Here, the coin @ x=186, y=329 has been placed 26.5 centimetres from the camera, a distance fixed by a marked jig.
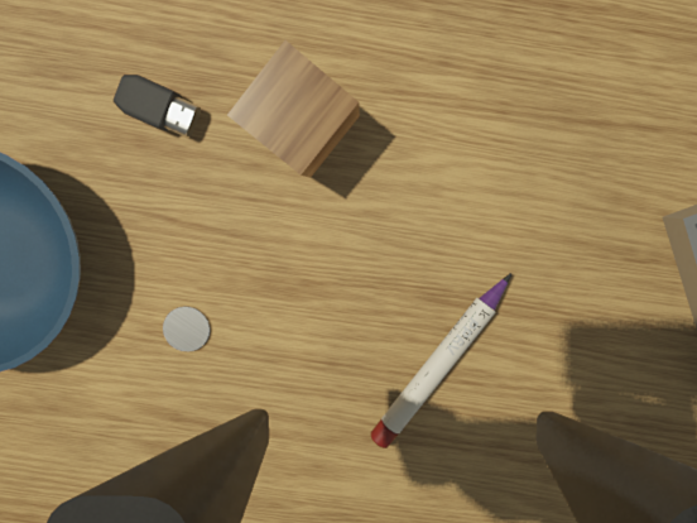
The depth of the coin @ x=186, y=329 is 26.5 centimetres.
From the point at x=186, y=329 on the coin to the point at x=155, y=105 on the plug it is 11.4 centimetres.
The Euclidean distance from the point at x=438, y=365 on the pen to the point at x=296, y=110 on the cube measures 14.4 centimetres.
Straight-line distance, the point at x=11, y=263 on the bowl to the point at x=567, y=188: 28.9 centimetres.
